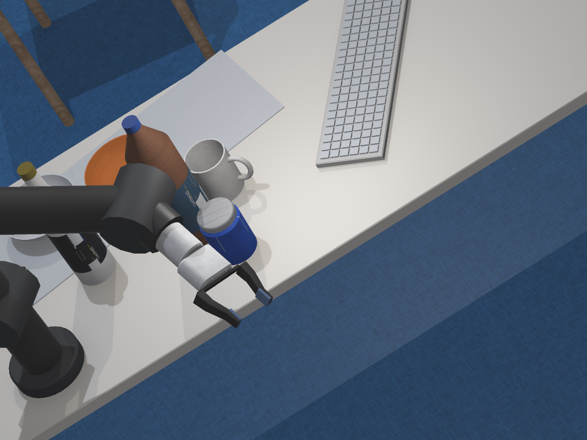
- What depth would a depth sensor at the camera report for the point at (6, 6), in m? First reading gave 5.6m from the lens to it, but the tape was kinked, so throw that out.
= 5.51
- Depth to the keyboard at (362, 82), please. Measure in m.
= 3.95
